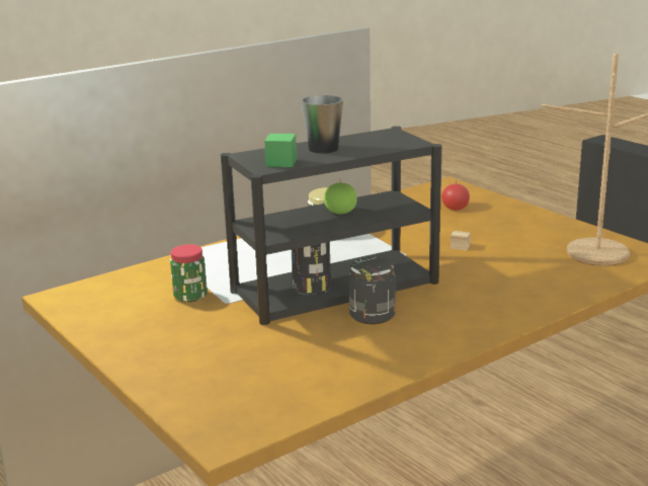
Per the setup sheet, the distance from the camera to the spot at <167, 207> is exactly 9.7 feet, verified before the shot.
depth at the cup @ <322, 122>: 6.9 feet
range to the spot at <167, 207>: 9.7 feet
